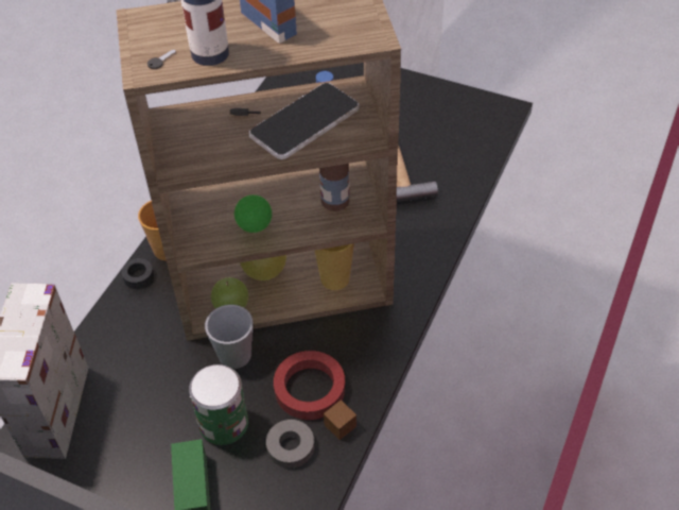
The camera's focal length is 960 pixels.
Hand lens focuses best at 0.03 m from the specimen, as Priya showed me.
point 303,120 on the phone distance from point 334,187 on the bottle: 0.13 m.
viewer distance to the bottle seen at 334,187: 1.43 m.
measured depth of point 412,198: 1.72 m.
